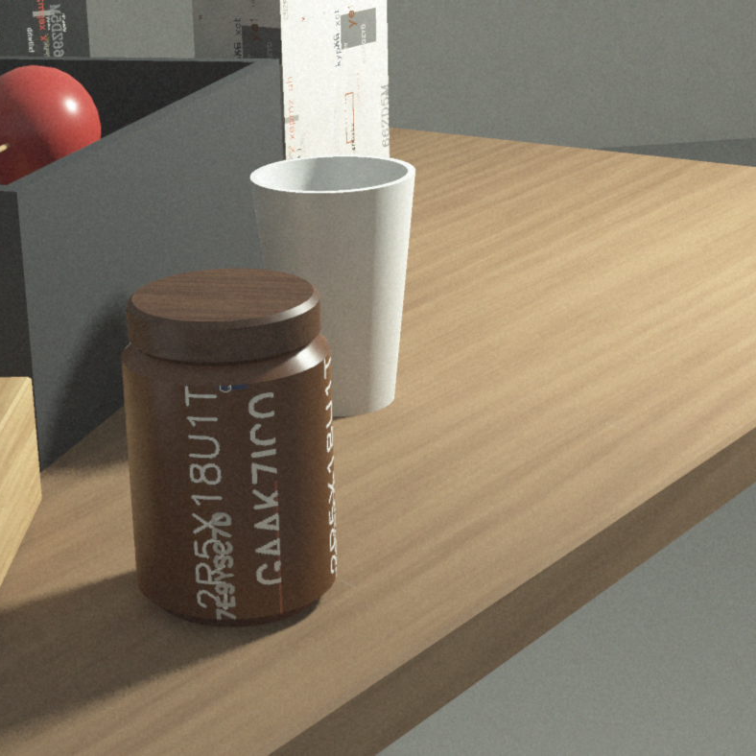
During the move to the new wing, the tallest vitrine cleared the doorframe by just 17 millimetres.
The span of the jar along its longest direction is 122 millimetres.
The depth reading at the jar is 582 millimetres.
